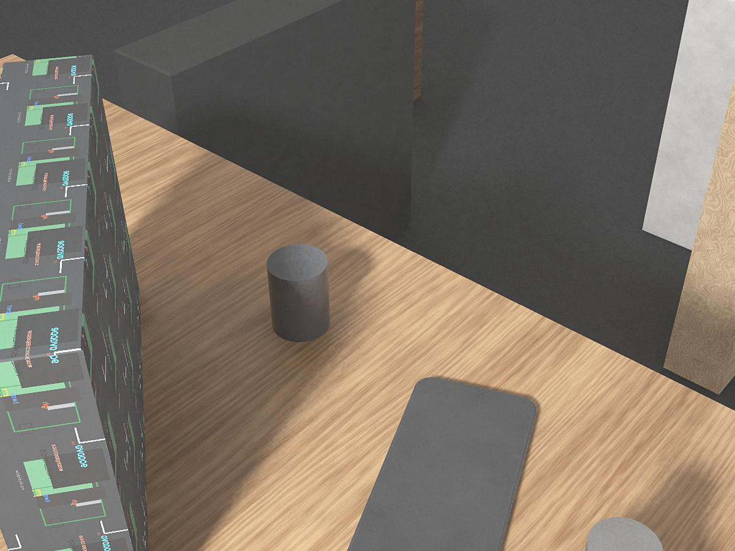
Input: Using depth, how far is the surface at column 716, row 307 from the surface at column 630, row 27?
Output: 175.6 cm
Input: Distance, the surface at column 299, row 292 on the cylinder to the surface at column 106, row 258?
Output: 15.7 cm
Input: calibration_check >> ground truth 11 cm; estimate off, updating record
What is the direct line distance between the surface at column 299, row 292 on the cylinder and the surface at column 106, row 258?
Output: 11 cm
